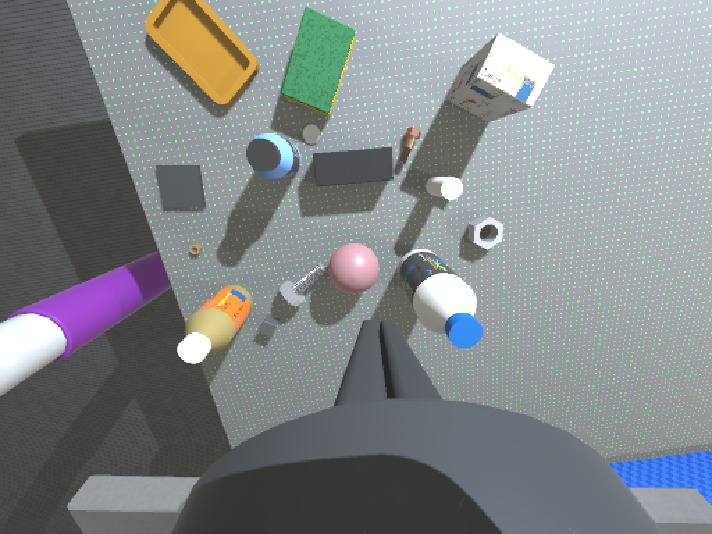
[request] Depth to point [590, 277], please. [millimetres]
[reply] 439
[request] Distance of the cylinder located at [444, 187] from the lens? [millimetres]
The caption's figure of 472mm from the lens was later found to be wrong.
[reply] 326
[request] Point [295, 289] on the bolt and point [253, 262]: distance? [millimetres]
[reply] 74
